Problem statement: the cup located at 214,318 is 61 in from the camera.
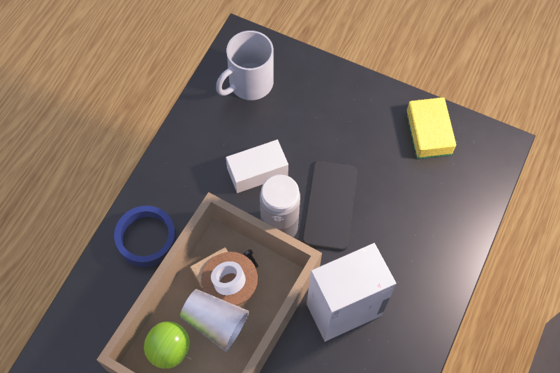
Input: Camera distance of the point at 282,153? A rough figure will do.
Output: 69 in
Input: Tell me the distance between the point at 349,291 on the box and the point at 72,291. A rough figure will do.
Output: 24 in
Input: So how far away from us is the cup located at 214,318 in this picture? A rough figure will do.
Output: 61 in
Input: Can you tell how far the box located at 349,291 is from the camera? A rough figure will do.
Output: 57 in
